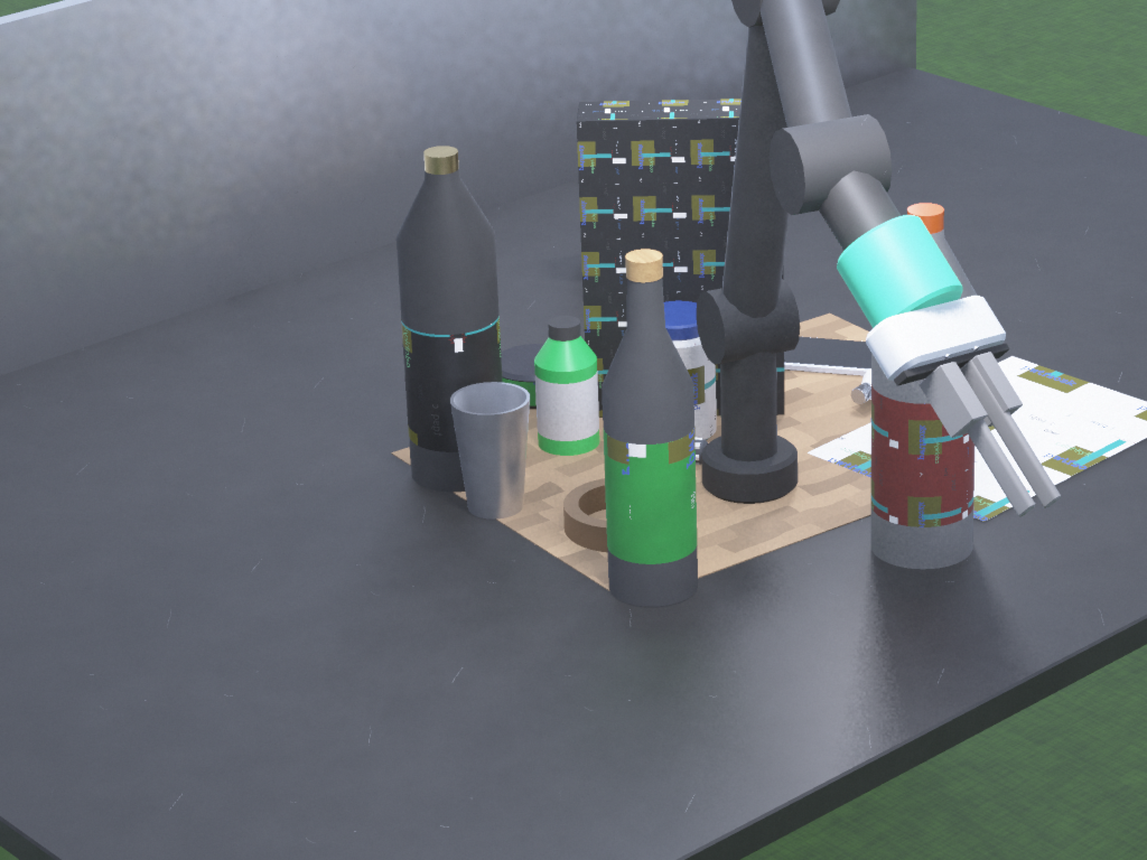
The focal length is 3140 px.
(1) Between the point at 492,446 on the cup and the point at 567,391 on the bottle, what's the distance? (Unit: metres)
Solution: 0.15m
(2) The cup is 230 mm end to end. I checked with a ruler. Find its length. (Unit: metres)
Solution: 0.23m
